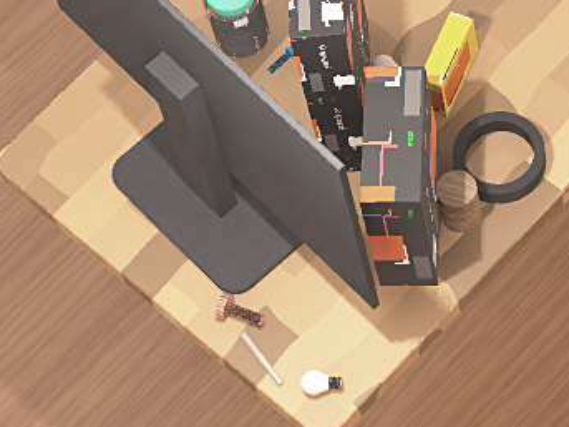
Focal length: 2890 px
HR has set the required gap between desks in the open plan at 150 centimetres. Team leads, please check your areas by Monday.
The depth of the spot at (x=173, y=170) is 315 centimetres.
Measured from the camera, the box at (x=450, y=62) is 310 centimetres away.
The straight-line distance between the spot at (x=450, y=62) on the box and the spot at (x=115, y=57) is 36 centimetres.
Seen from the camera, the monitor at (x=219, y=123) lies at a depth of 294 centimetres.
